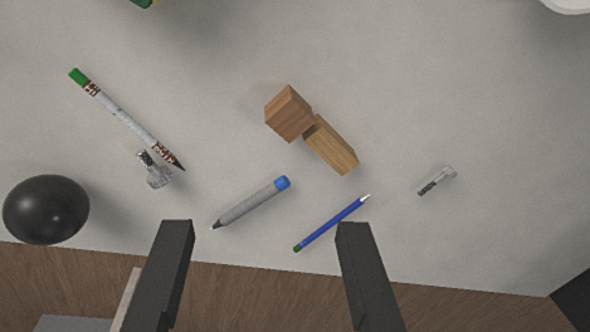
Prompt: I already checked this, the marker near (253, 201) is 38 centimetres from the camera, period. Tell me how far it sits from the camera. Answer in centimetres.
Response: 38 cm

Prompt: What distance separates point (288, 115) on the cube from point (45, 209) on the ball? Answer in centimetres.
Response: 27.3 cm

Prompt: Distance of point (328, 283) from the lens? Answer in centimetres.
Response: 217.9 cm

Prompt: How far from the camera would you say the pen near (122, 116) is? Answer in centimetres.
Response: 29.4 cm

